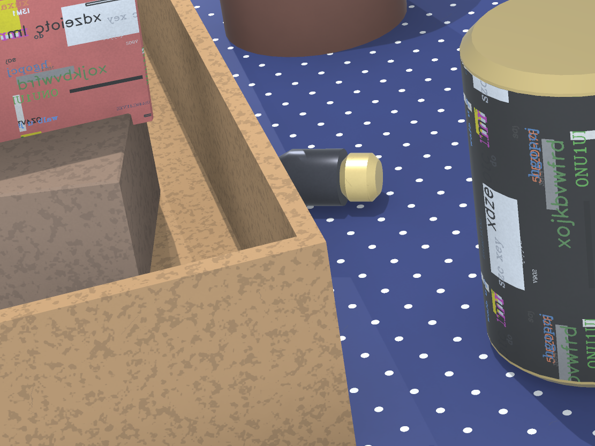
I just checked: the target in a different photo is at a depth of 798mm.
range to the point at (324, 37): 804mm.
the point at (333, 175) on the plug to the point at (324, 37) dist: 150mm.
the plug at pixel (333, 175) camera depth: 670mm.
